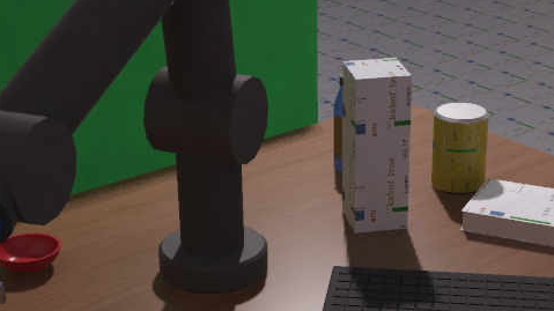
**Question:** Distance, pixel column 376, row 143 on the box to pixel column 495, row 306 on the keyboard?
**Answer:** 0.28 metres

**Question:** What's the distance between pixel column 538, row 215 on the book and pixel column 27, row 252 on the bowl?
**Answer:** 0.64 metres

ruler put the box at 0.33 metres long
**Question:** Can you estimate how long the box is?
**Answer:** 0.33 metres

